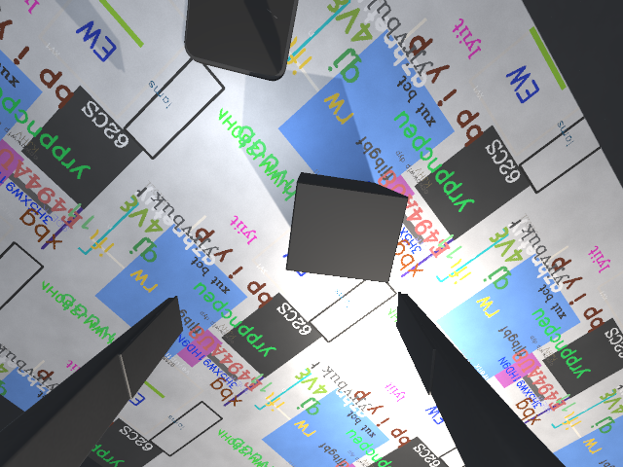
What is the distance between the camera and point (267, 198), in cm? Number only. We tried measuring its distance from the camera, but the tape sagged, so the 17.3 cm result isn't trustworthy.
24.1
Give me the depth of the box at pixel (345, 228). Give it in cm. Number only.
16
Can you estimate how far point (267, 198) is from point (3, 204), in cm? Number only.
22.3
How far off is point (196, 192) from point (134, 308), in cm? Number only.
12.9
